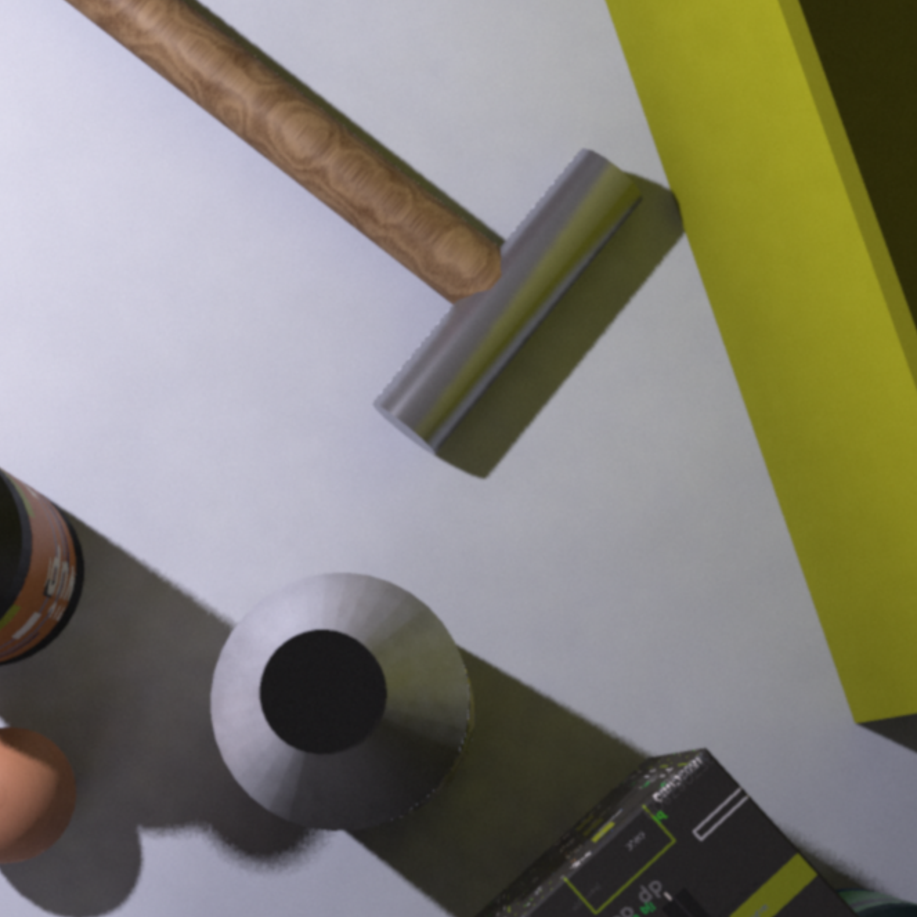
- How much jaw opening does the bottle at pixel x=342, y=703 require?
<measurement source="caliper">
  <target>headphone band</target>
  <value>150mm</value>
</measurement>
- 68mm
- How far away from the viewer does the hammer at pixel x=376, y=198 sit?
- 664mm
